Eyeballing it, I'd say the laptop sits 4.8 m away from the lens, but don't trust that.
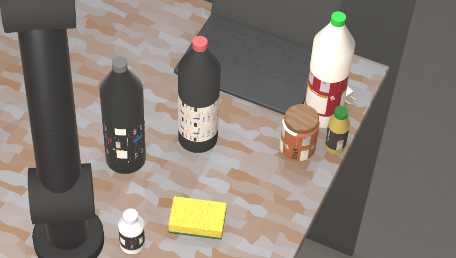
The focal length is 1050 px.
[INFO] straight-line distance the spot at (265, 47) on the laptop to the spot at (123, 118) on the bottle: 0.5 m
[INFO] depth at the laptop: 2.5 m
